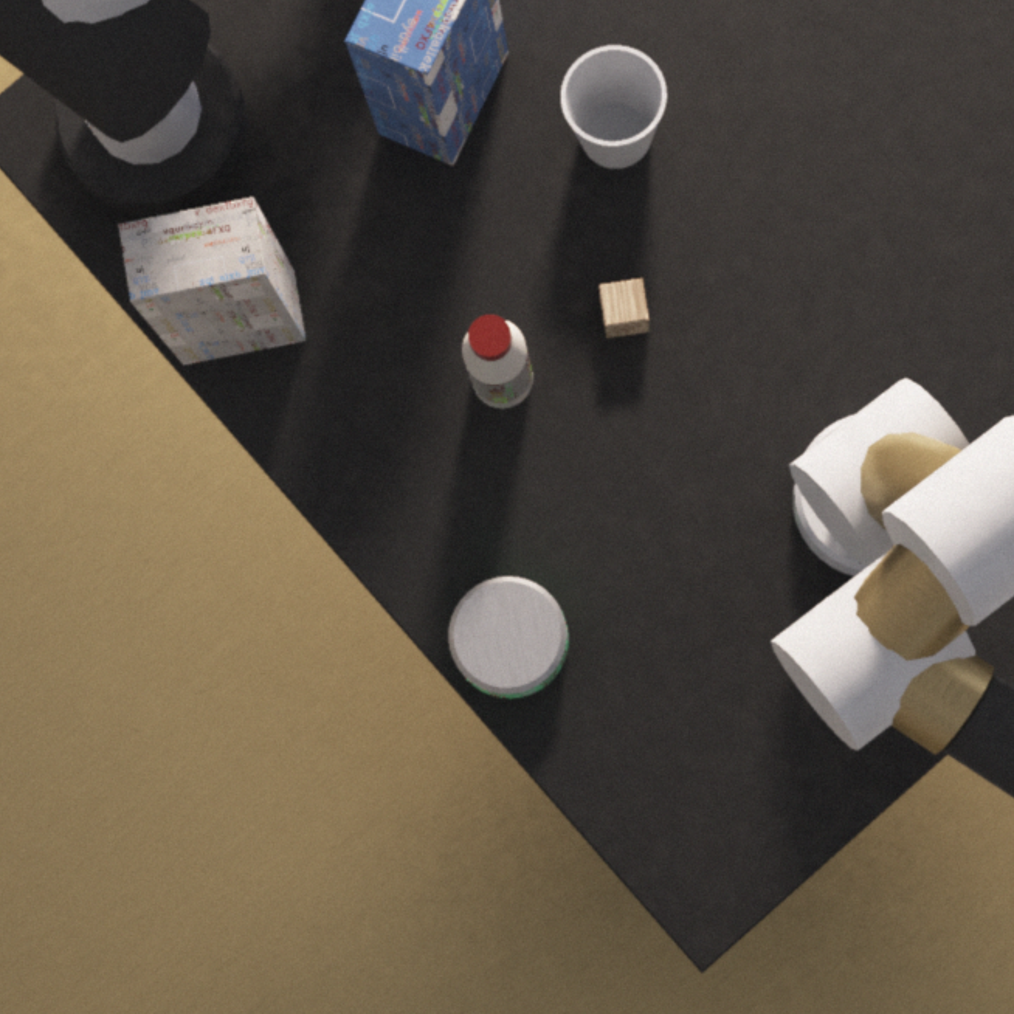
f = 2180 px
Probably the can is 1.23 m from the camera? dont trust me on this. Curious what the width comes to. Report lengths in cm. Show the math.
Depth ≈ 155.8 cm
Opposite edges: (456, 663), (560, 611)
Span in pixels = sqrt((560 - 456)^2 + (663 - 611)^2) = 116 px
Real span = depth * span in pixels / focal length = 155.8 * 116 / 2180 = 8.3 cm
